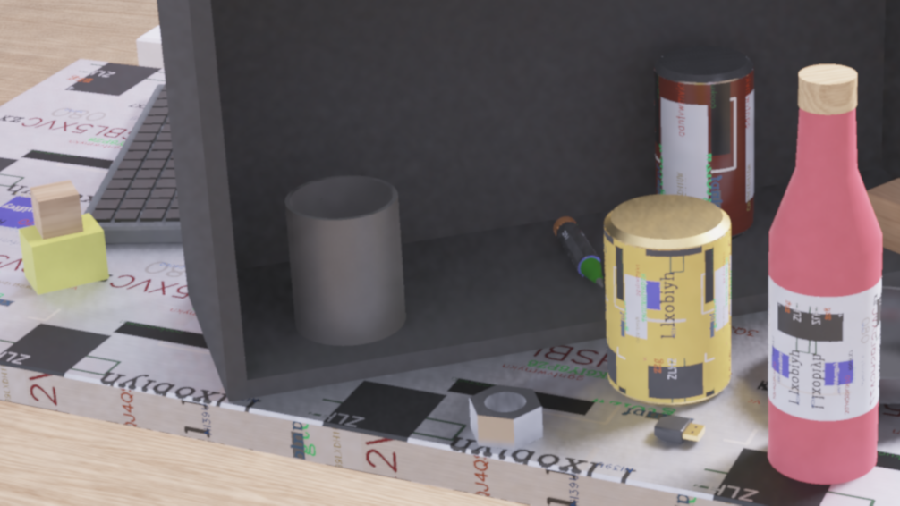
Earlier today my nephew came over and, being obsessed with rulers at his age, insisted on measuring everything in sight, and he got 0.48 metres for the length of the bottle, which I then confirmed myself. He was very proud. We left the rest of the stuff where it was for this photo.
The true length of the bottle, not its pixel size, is 0.48 metres.
